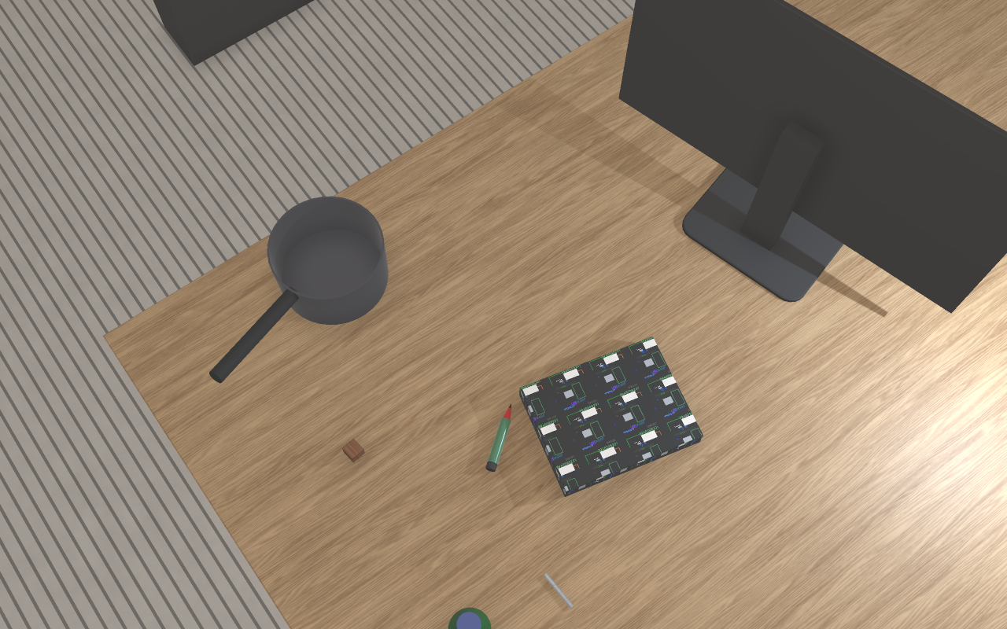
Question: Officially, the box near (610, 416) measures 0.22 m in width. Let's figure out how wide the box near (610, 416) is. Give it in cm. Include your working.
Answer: Actual size ≈ 22.0 cm (given)
Answer: 22.0 cm
